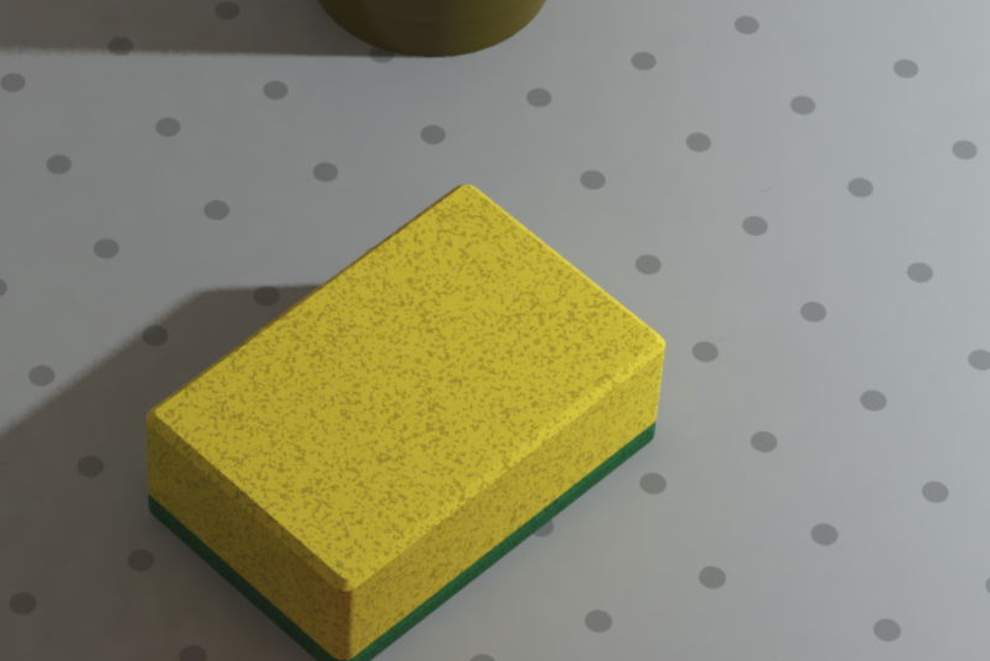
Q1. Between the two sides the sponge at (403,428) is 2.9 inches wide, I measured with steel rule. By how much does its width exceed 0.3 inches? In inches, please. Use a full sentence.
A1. That would be 2.6 inches.

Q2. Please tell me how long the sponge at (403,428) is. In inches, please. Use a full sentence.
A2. The overall length of the sponge at (403,428) works out to 4.2 inches.

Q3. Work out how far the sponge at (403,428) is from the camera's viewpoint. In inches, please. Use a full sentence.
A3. The distance between the lens and the sponge at (403,428) is 39.4 inches.

